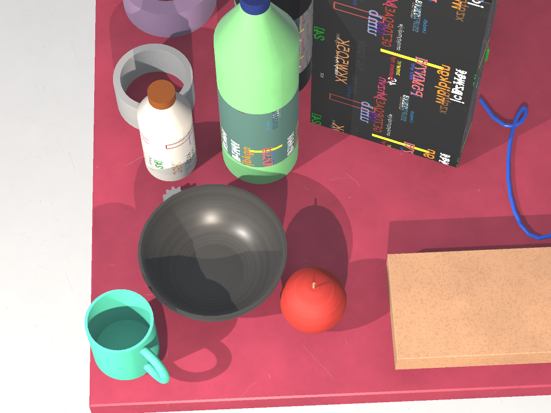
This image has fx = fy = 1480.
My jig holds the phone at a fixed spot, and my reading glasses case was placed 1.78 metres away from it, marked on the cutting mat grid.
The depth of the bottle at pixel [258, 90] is 1.52 metres.
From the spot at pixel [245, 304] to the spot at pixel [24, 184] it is 1.13 metres.
